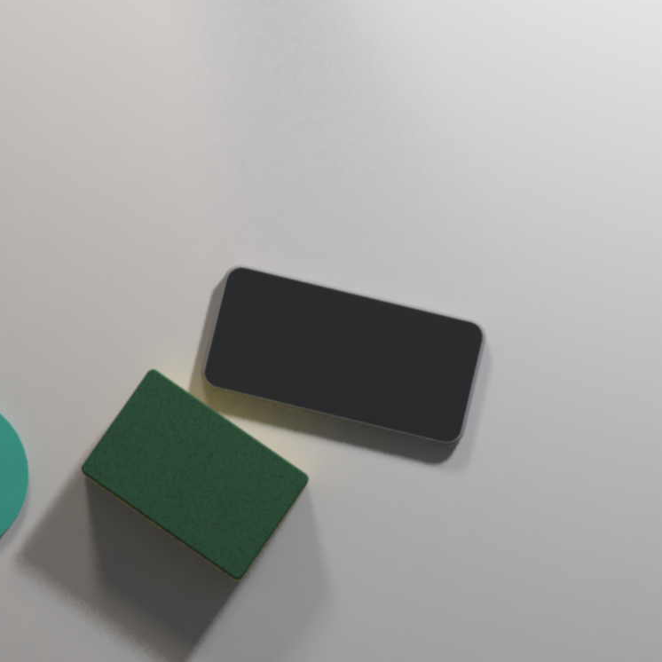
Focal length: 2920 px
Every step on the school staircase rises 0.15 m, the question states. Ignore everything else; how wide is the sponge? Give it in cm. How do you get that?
Depth ≈ 159.7 cm
Edges: (158, 527), (231, 422)
Span in pixels = √((231 − 158)² + (527 − 422)²) = 128 px
Real span = depth × span in pixels / focal length = 159.7 × 128 / 2920 = 7.0 cm
